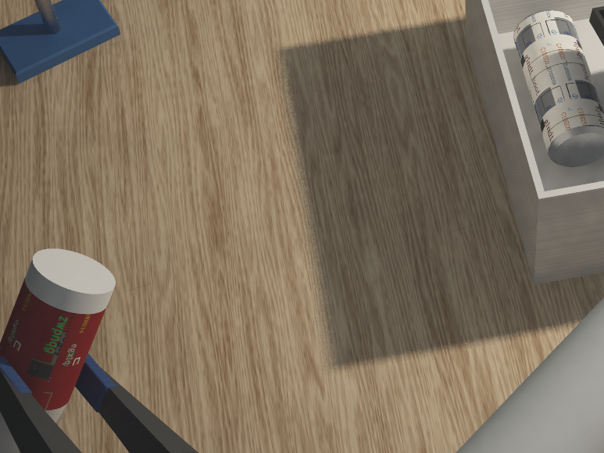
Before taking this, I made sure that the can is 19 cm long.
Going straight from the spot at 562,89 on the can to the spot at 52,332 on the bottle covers 63.1 cm.
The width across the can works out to 7.2 cm.
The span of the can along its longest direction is 19 cm.
